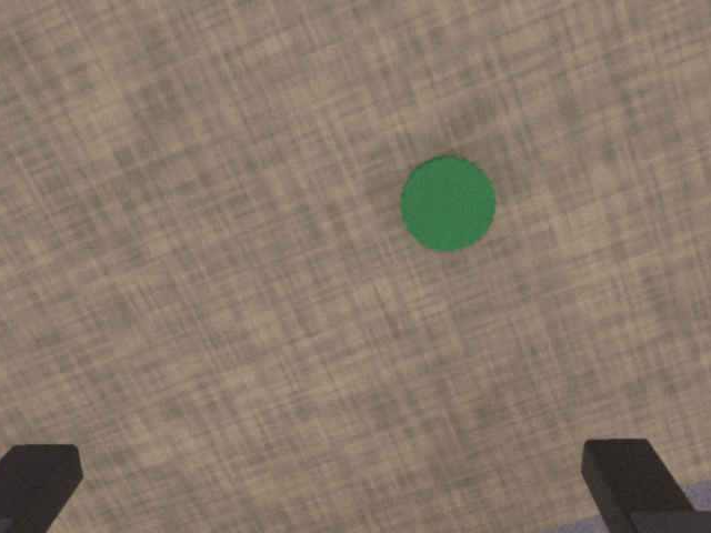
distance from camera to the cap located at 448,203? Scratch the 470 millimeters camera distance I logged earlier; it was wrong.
378 millimeters

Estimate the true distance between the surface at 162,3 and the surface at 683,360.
385 millimeters

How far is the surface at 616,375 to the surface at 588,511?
106 millimeters

